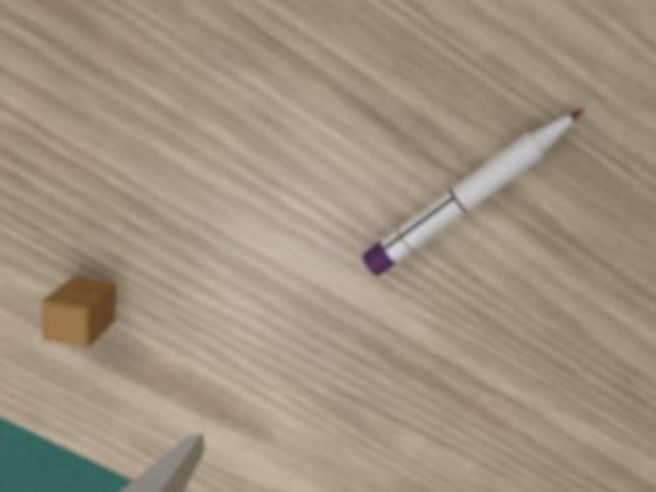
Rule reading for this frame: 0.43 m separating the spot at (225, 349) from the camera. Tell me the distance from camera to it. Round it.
You said it's 0.43 m.
